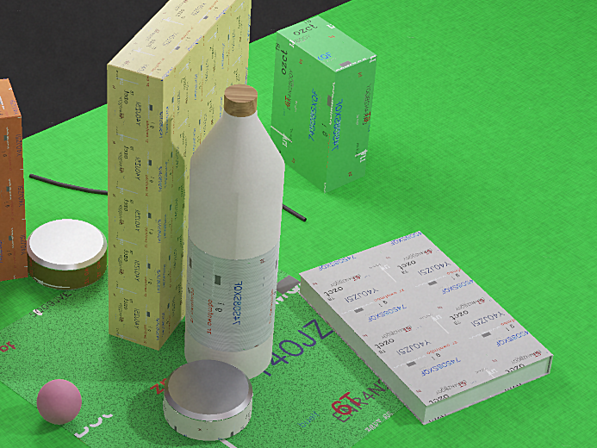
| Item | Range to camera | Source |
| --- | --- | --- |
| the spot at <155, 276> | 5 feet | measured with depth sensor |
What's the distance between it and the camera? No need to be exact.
I'll go with the given 5 feet.
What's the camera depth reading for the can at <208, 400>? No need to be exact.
It's 5 feet away.
